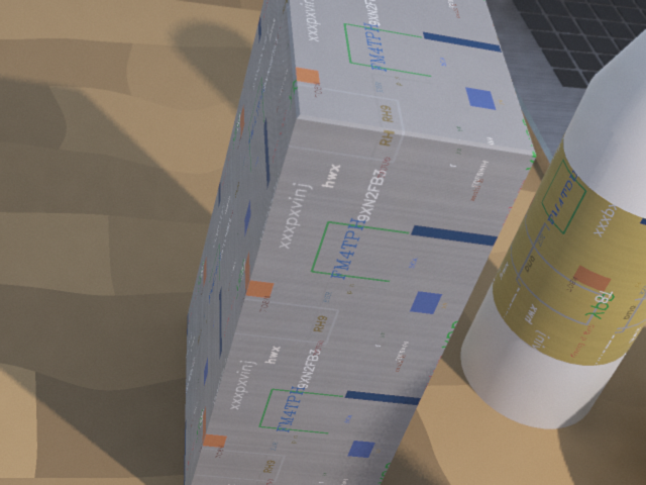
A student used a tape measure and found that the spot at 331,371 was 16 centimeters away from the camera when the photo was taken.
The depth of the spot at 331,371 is 16 centimeters.
